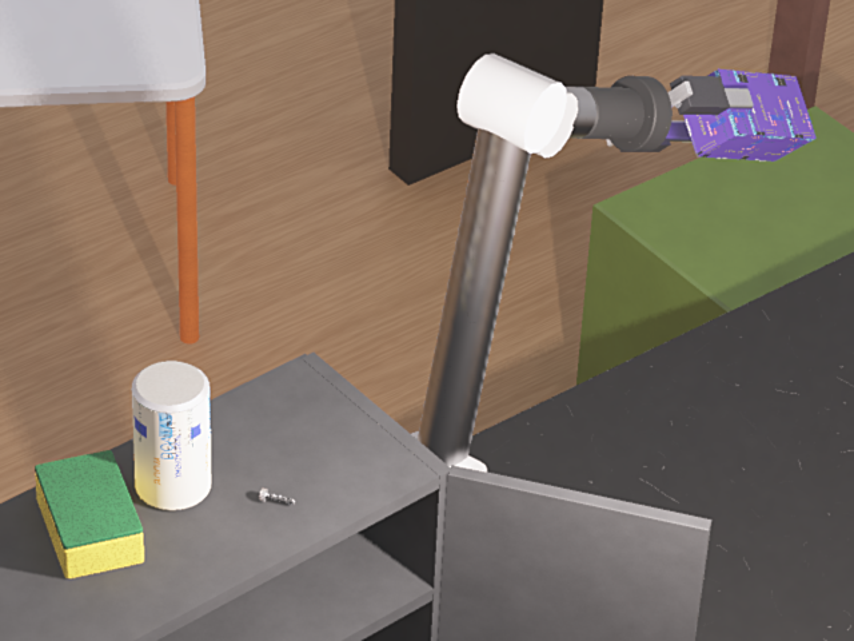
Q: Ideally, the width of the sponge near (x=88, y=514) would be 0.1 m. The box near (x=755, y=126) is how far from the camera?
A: 3.01 m
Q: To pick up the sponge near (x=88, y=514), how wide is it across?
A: 0.08 m
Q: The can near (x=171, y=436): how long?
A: 0.13 m
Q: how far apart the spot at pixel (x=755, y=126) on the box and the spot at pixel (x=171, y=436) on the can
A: 0.85 m
